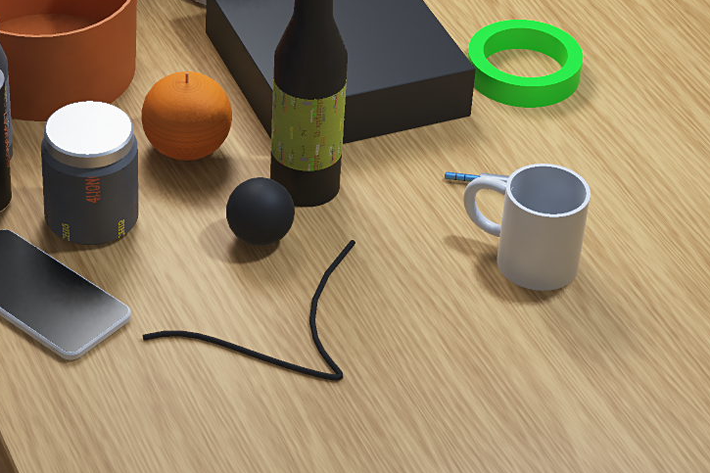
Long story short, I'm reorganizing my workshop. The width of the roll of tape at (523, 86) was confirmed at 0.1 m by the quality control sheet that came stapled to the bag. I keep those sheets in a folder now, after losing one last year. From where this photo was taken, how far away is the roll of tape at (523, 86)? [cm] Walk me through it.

Actual size ≈ 10.0 cm, as given
Edge pixels: (471, 63), (582, 63)
Apparent size = 582 − 471 = 111 px
Focal length ≈ 2120 px
Distance from the camera = focal length × actual size / apparent size = 2120 × 10.0 / 111 = 191.0 cm
